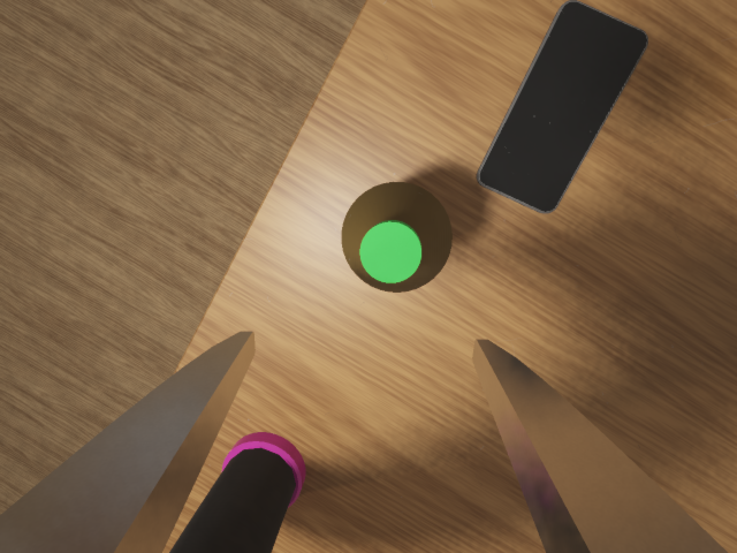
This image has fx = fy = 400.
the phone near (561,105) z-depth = 339 millimetres
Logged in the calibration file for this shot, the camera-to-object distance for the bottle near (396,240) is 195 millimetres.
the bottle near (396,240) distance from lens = 195 millimetres
